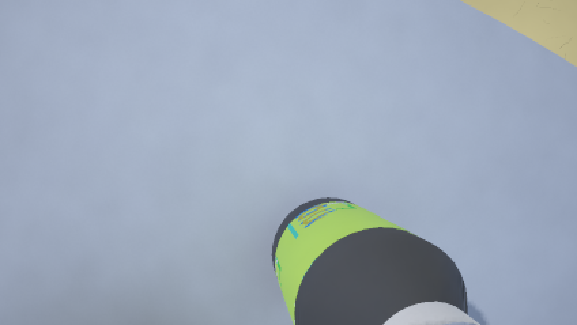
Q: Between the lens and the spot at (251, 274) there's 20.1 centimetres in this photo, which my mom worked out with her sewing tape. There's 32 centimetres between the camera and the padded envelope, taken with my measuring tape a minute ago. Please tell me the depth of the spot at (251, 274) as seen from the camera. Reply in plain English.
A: In camera coordinates, the spot at (251, 274) has a depth of 20.1 centimetres.
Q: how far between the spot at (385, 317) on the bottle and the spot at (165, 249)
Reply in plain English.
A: Going straight from the spot at (385, 317) on the bottle to the spot at (165, 249) covers 12.5 centimetres.
